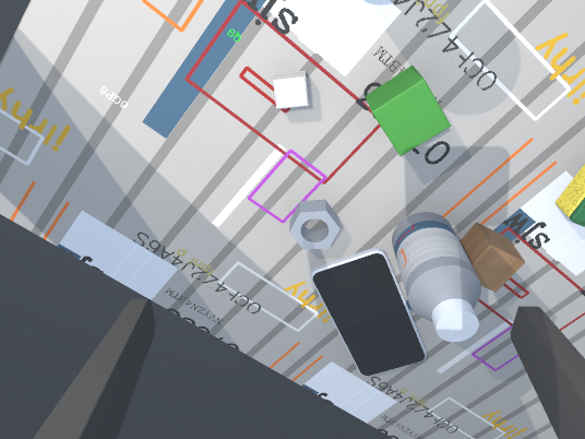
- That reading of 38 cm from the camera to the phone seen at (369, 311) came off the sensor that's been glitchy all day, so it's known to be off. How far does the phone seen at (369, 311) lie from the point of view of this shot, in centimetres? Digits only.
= 47
